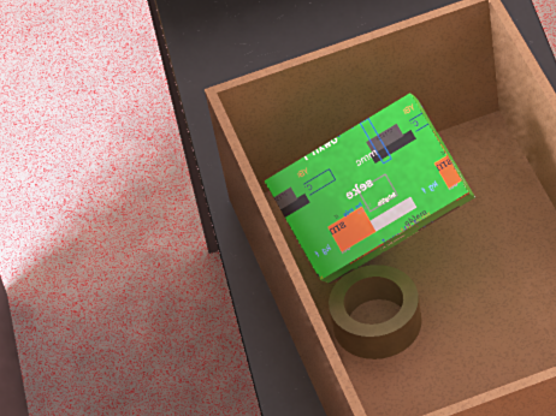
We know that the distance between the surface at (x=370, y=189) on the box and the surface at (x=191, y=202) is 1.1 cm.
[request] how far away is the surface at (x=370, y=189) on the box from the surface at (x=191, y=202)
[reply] 1.1 cm can't be right. It looks like about 1.1 metres.
